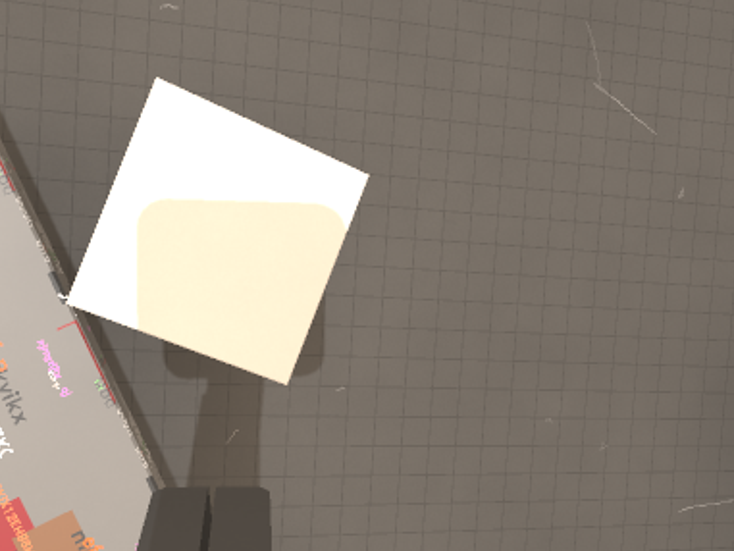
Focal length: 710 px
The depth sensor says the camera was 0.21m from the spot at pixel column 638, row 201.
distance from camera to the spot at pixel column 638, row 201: 0.21m
